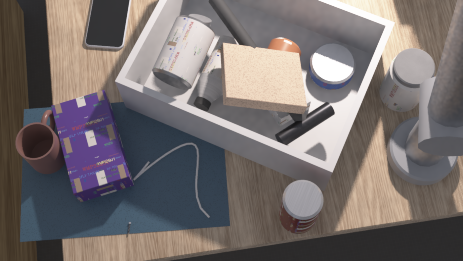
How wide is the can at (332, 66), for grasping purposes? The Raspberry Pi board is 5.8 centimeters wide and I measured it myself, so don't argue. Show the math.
Distance ~ 128.1 cm
Edges: (310, 59), (353, 72)
Span in the image = sqrt((353 - 310)**2 + (72 - 59)**2) = 45 px
Focal length ~ 690 px
Physical span = distance * span in the image / focal length = 128.1 * 45 / 690 = 8.4 cm
